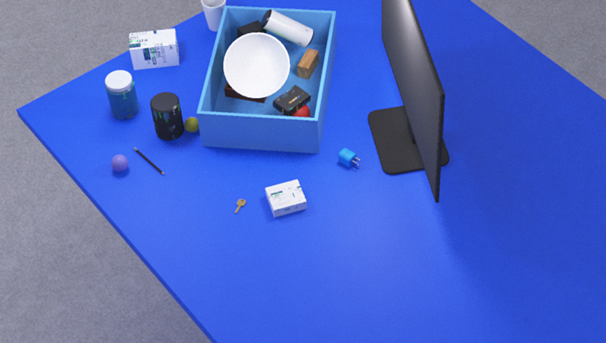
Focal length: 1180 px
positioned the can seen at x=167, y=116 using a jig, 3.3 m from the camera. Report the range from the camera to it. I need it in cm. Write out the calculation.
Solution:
Distance from the camera = 330.0 cm, as given
No estimate is needed, so the answer is 330.0 cm.
